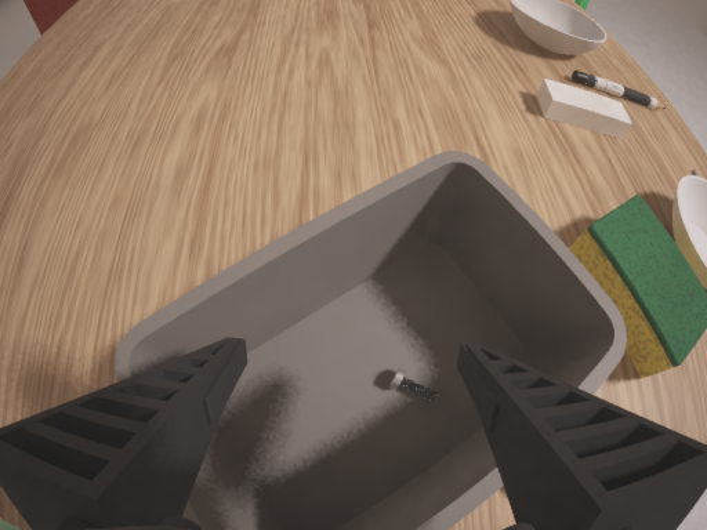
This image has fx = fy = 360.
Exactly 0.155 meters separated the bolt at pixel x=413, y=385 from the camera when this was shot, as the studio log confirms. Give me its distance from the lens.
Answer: The depth is 0.155 meters.
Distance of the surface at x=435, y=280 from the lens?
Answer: 0.185 meters from the camera.
